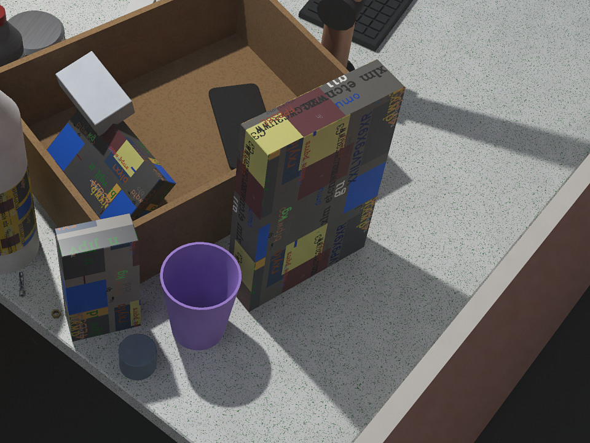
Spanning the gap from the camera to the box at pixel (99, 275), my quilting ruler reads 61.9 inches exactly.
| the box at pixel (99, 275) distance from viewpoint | 61.9 inches. |
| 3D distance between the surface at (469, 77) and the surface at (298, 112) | 28.7 inches. |
